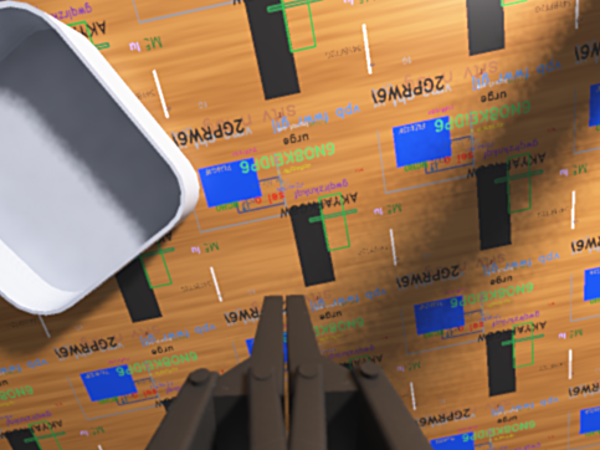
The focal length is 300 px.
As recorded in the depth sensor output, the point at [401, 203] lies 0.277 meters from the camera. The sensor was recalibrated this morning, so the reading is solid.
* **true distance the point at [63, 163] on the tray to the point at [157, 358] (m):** 0.201
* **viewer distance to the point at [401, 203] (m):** 0.277
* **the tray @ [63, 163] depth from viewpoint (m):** 0.248
